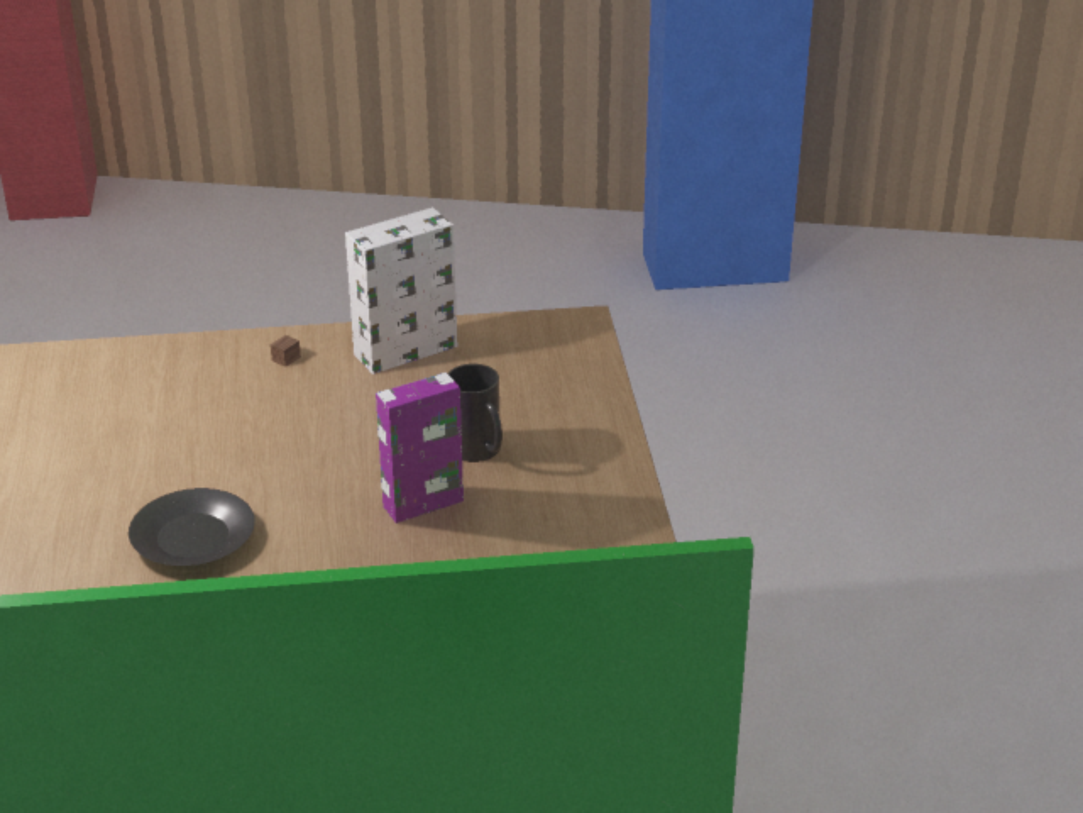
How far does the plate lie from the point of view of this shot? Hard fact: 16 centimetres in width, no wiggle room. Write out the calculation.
True size: about 16.0 cm, as given
Endpoints: (129, 526), (252, 526)
Apparent size = 252 - 129 = 123 px
Focal length: about 1820 px
Depth = focal length * true size / apparent size = 1820 * 16.0 / 123 = 236.7 cm
